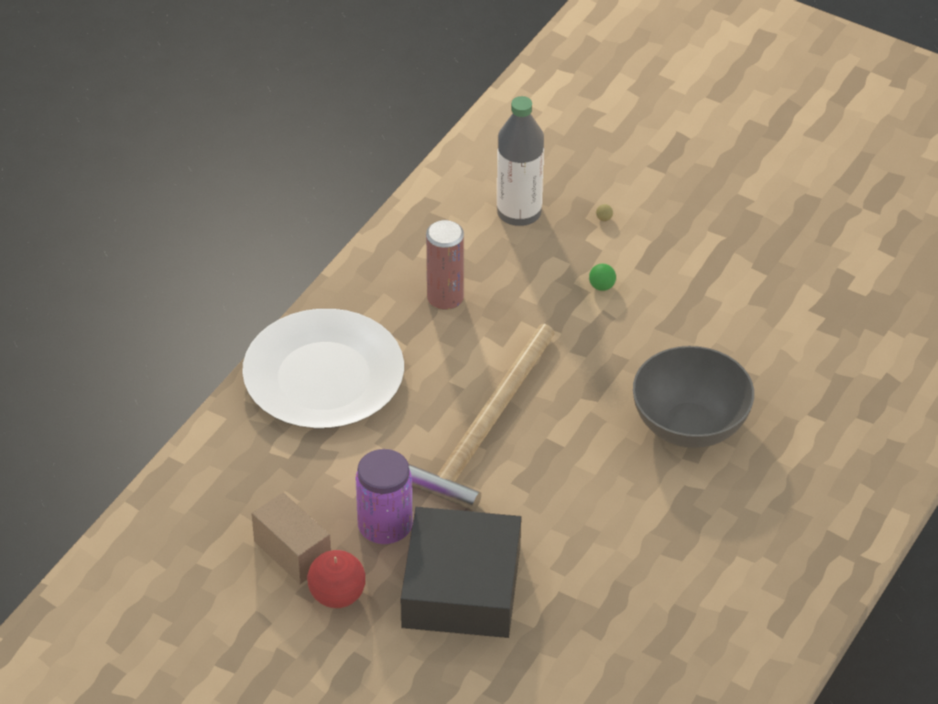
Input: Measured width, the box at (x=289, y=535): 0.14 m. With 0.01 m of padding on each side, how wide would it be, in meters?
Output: 0.16 m
